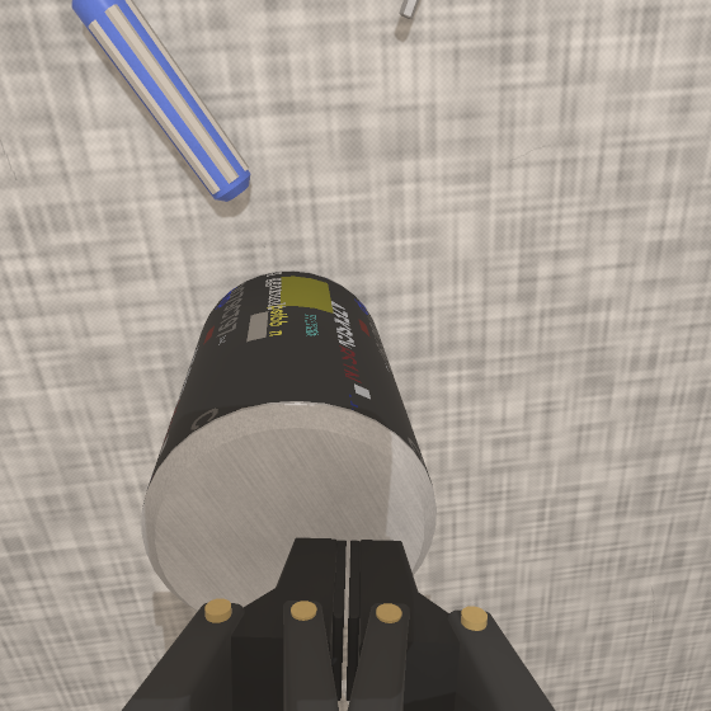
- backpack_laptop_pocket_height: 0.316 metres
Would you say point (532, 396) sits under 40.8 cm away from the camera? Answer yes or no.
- yes
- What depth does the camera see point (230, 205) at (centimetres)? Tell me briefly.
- It's roughly 21.5 cm from the lens.
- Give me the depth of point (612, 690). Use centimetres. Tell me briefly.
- 36.3 cm from the camera.
